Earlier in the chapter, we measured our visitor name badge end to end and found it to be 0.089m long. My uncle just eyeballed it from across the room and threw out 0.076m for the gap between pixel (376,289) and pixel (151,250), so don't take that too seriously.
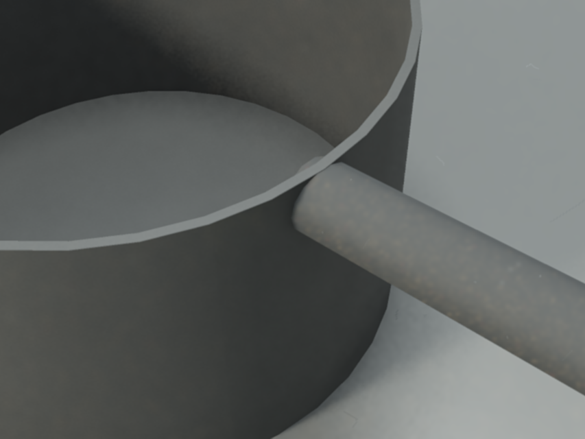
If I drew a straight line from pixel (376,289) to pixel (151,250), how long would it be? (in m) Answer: About 0.113m
